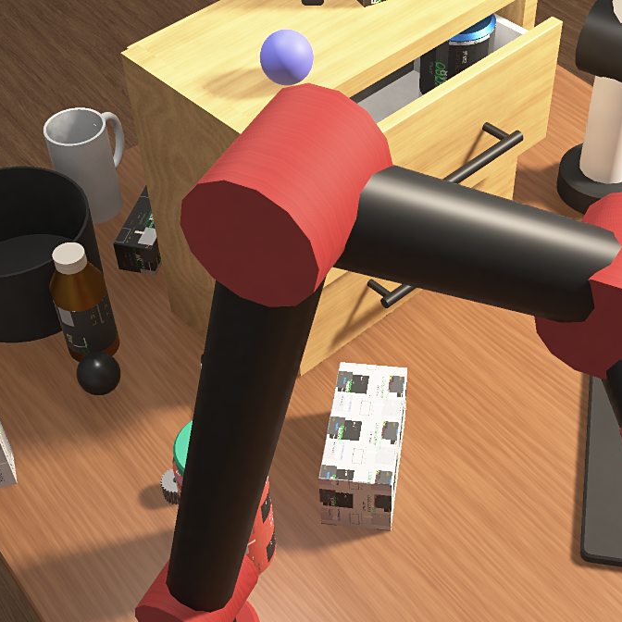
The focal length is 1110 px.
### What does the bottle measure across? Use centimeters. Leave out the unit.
5.1

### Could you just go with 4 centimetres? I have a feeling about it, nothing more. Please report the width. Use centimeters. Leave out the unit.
5.1

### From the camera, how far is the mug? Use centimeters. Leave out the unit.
119.2

